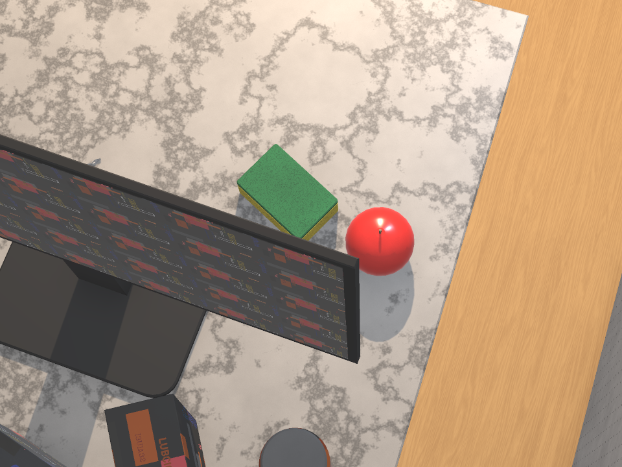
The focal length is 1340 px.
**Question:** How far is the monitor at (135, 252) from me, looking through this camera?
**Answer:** roughly 43.9 in

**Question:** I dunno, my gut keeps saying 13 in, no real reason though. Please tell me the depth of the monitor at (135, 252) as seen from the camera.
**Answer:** roughly 43.9 in

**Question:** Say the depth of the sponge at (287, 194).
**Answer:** roughly 55.1 in

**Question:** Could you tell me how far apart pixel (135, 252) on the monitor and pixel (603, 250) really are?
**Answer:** roughly 51.7 in

